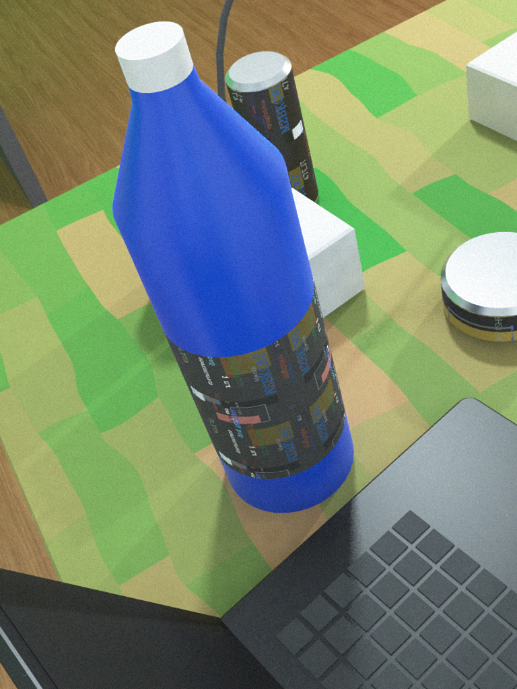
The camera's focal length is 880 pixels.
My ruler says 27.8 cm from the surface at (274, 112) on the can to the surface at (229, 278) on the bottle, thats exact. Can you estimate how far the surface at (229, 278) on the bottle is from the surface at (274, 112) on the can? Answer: It's 27.8 cm, as stated.
